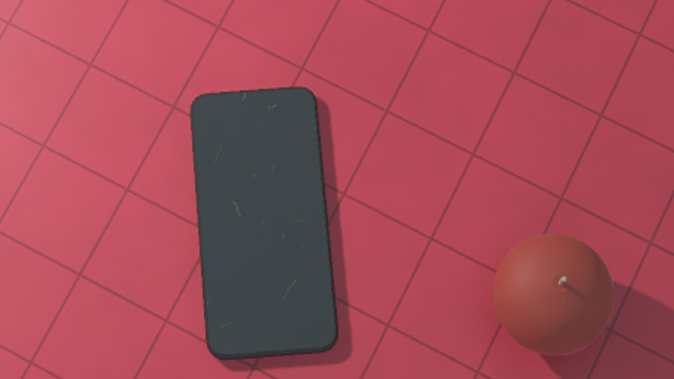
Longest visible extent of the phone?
15 cm
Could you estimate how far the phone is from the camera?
112 cm
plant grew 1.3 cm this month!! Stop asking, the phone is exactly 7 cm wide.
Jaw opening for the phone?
7 cm
